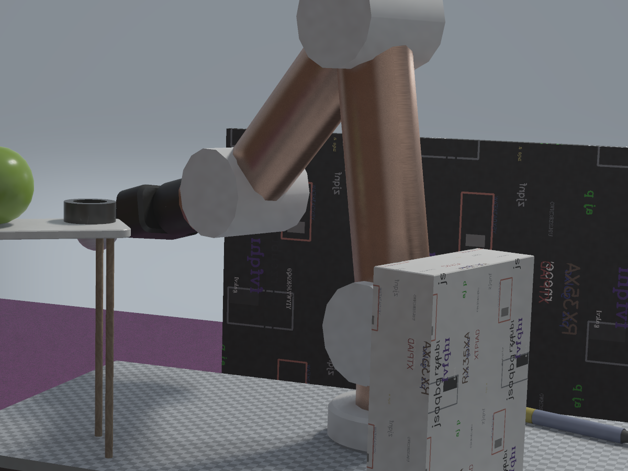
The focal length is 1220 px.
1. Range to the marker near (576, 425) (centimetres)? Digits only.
125.8
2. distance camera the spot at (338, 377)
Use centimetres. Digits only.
179.7
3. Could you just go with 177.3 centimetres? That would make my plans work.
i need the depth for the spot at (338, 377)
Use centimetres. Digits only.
179.7
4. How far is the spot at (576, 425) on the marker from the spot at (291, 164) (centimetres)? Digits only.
40.4
